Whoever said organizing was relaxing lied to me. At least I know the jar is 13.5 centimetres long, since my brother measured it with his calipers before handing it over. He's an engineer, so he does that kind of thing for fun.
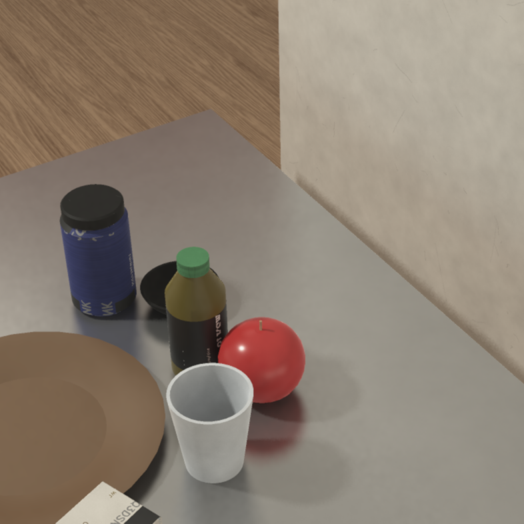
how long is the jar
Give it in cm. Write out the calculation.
True size = 13.5 cm (given)
So the length is 13.5 cm.
